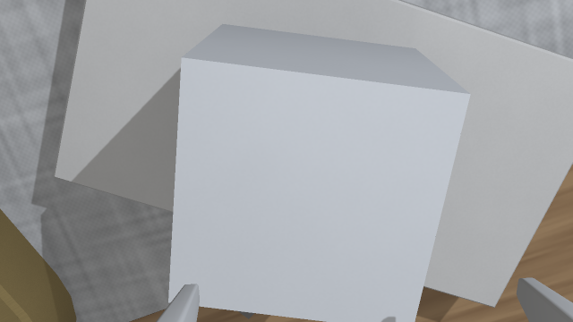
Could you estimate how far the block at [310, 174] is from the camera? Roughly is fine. 13 centimetres
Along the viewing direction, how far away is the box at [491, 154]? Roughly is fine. 19 centimetres
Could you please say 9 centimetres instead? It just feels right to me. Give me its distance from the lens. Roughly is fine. 19 centimetres
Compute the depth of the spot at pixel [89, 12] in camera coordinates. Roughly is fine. 18 centimetres
